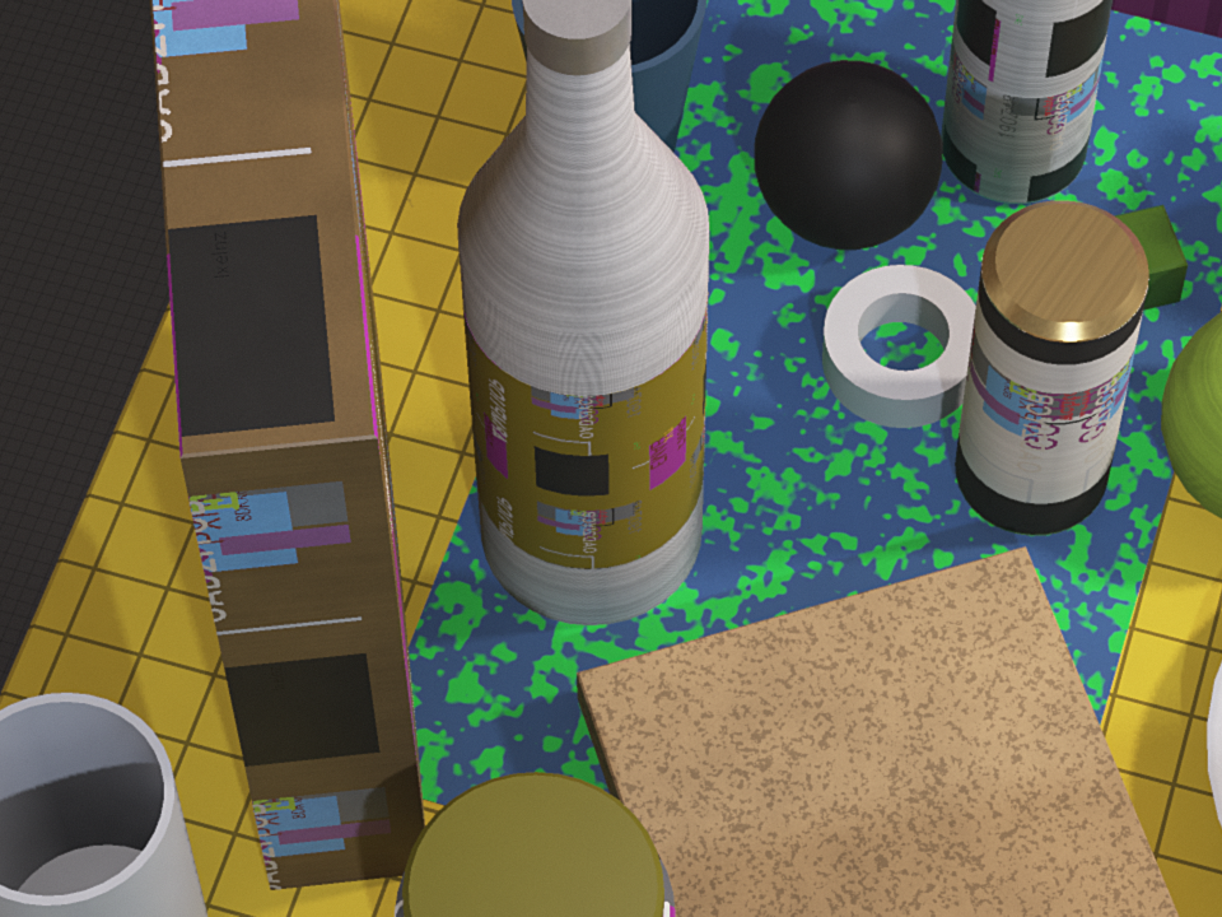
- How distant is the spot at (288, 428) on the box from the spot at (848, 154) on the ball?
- 14.3 inches
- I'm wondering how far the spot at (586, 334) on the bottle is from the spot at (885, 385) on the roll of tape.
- 8.3 inches
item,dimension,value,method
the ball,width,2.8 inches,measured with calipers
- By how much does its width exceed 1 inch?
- 1.8 inches
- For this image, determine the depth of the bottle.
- 49.3 inches
